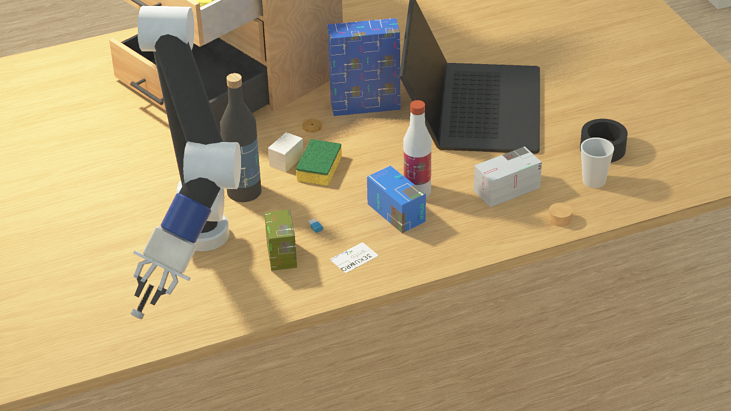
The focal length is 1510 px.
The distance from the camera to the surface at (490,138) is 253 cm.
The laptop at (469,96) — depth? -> about 262 cm
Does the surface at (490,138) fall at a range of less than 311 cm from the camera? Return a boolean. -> true
